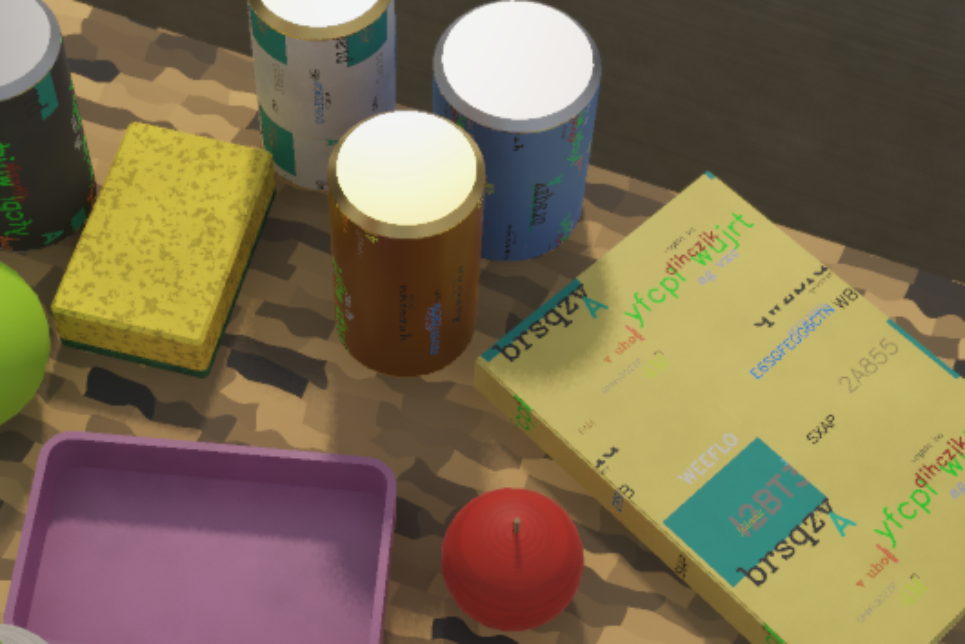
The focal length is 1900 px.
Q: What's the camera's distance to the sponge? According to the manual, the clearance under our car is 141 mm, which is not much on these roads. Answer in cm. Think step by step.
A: Physical size ≈ 11.5 cm
Edges: (123, 359), (205, 137)
Size in the image = √((205 − 123)² + (359 − 137)²) = 237 px
Depth = focal length × physical size / size in the image = 1900 × 11.5 / 237 = 92.2 cm
